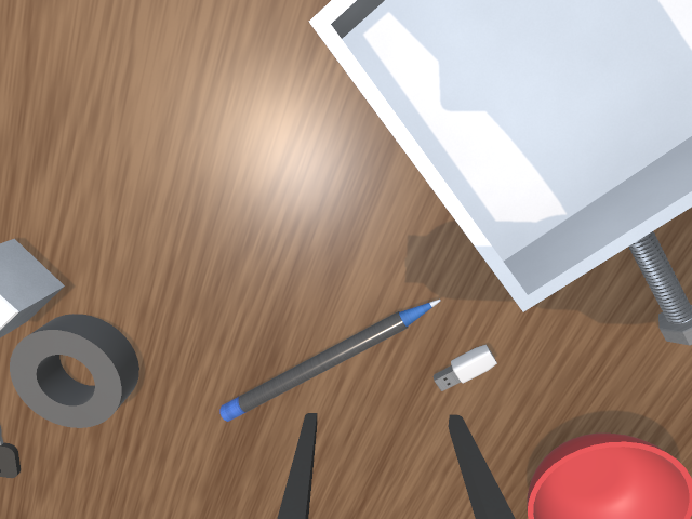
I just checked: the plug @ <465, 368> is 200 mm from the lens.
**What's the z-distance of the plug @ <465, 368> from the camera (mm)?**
200

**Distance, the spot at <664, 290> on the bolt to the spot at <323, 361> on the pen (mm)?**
145

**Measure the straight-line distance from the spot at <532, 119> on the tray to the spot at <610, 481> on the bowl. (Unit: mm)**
182

